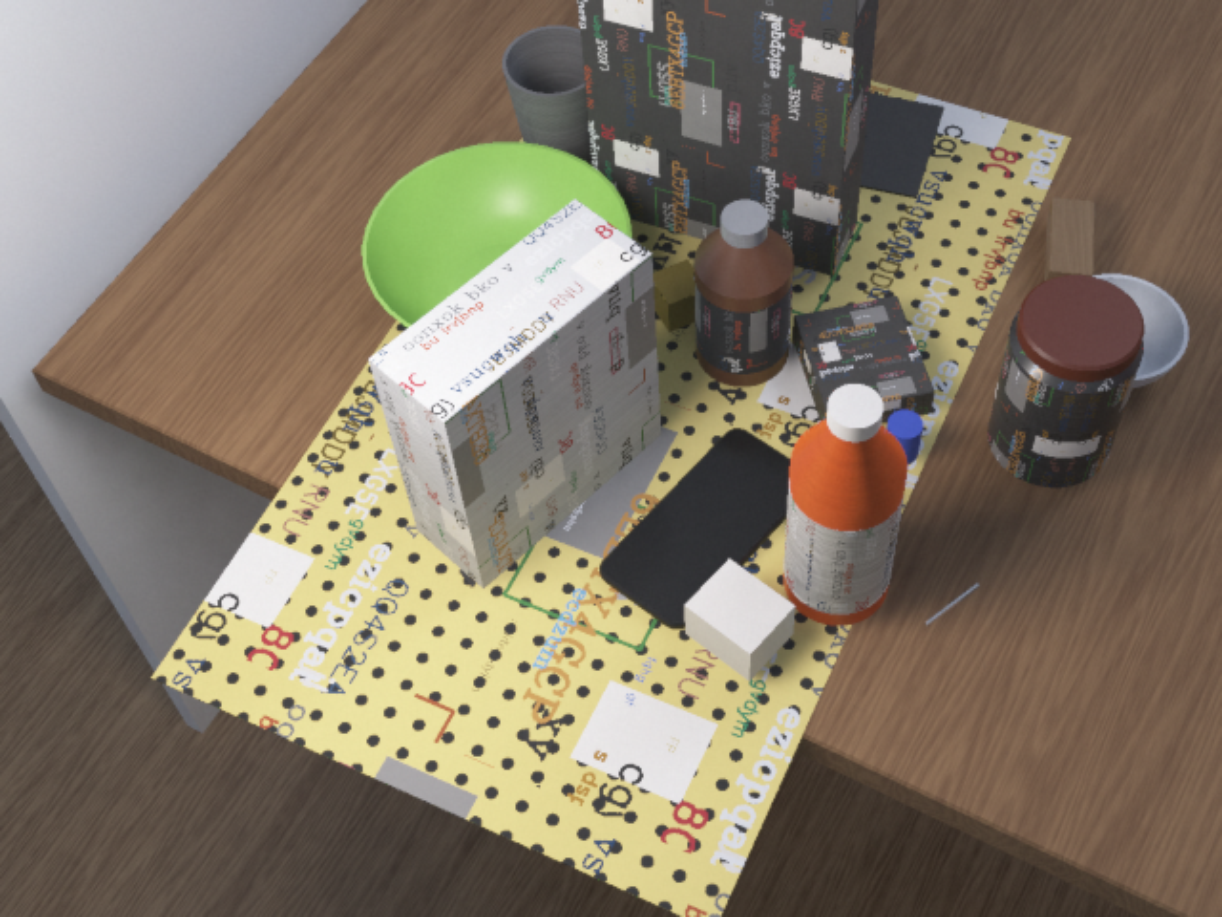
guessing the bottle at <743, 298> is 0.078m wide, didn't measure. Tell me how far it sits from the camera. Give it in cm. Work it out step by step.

Real span ≈ 6.2 cm
Edges: (695, 293), (791, 293)
Span in pixels = 791 − 695 = 96 px
Focal length ≈ 1690 px
Depth = focal length × real span ÷ span in pixels = 1690 × 6.2 ÷ 96 = 109.1 cm
